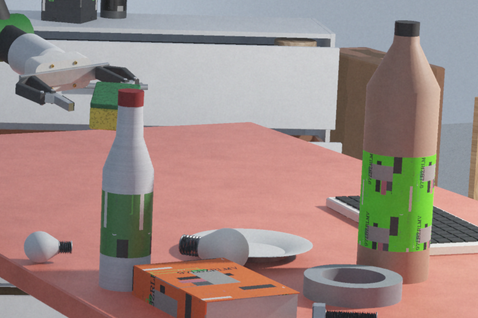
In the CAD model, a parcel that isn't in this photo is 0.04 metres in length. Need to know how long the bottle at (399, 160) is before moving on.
The overall length of the bottle at (399, 160) works out to 0.3 metres.
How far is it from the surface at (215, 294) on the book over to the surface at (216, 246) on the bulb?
Going straight from the surface at (215, 294) on the book to the surface at (216, 246) on the bulb covers 0.22 metres.
